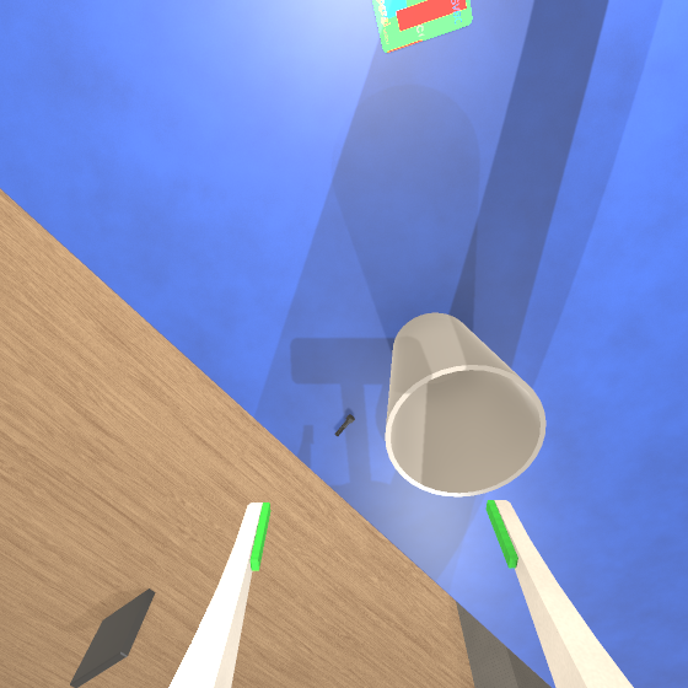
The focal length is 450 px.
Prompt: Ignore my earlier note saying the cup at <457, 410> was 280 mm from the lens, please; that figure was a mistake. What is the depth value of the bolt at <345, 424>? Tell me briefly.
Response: Roughly 380 mm from the viewpoint.

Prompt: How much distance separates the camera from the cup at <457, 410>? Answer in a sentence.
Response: The camera is 330 mm from the cup at <457, 410>.

